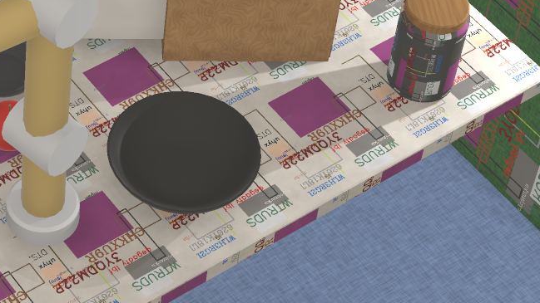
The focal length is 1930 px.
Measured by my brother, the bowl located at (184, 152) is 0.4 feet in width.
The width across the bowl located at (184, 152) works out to 0.4 feet.
